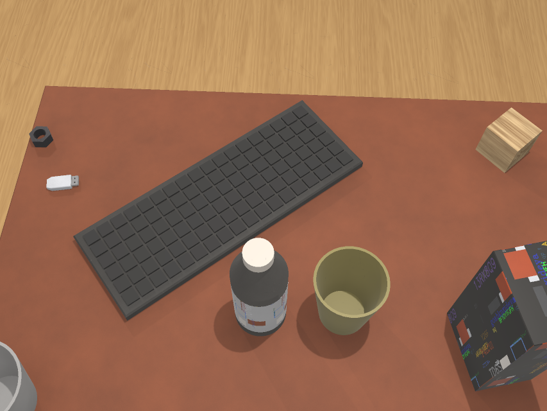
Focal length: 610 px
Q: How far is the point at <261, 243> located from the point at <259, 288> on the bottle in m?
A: 0.046 m.
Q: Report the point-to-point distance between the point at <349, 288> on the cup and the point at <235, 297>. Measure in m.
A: 0.155 m.
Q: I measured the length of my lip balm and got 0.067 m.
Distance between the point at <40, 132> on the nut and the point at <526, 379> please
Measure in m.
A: 0.681 m.
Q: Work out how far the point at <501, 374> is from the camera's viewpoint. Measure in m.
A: 0.604 m.
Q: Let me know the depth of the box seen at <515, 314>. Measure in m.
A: 0.539 m.
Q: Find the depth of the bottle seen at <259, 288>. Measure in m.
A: 0.587 m.
